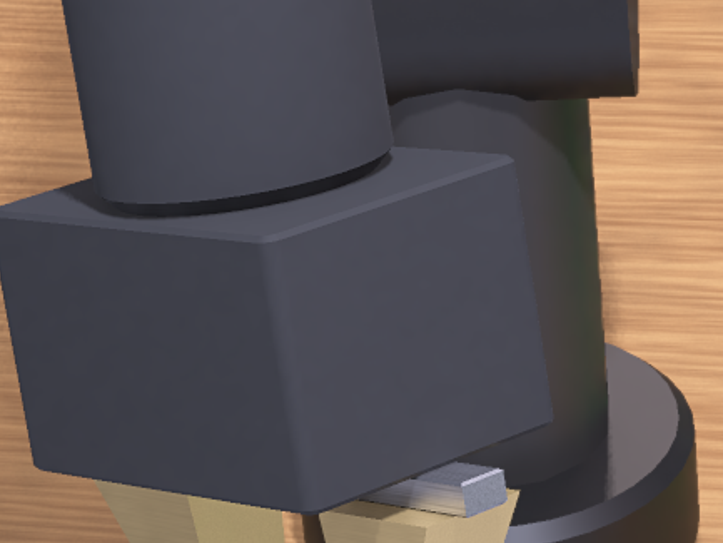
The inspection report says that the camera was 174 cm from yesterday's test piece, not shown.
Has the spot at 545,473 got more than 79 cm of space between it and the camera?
yes
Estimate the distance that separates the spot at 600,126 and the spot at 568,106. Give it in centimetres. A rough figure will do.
27 cm
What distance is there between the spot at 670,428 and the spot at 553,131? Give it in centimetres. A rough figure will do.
10 cm
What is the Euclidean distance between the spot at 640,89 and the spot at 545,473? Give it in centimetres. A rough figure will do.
27 cm
